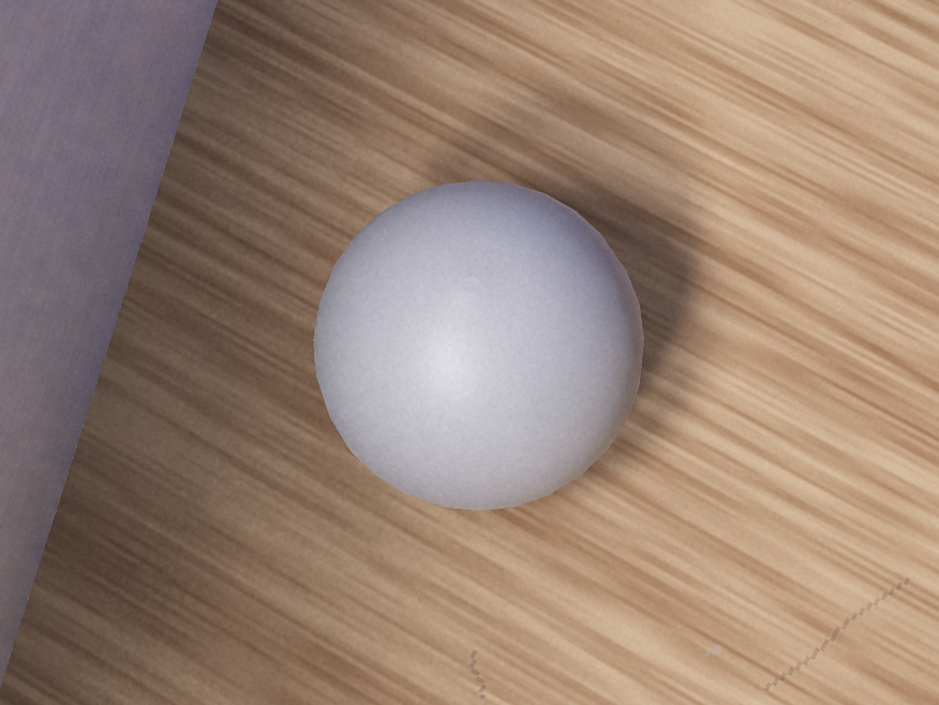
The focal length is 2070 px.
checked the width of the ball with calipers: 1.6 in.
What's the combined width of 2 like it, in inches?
3.2

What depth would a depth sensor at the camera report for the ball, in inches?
9.6

